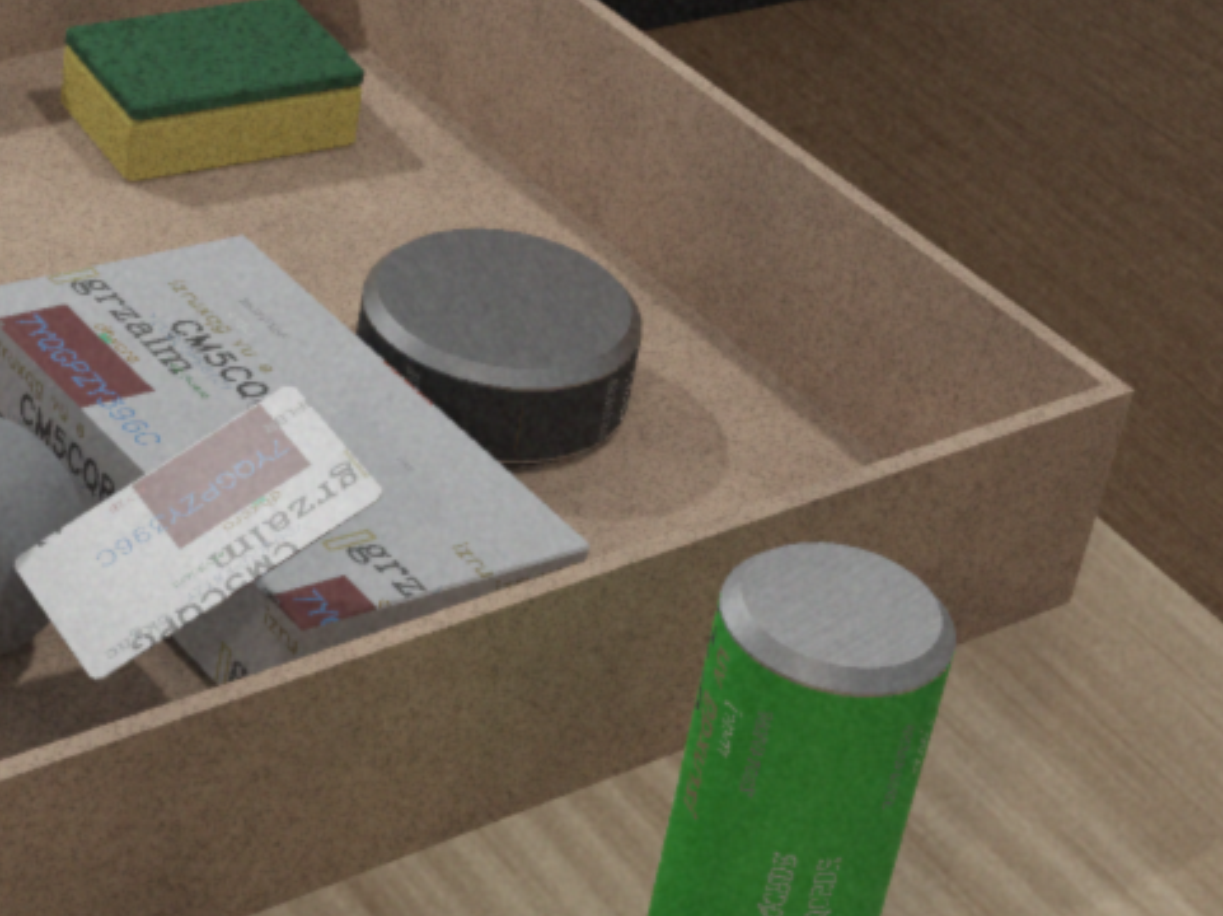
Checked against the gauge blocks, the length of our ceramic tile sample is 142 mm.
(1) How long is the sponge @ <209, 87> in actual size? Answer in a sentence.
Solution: I'd put the sponge @ <209, 87> at 97 mm.
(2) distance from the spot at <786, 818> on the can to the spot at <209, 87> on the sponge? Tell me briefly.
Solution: Roughly 435 mm in a straight line.
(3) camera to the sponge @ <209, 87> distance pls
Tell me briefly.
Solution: Roughly 1141 mm from the viewpoint.
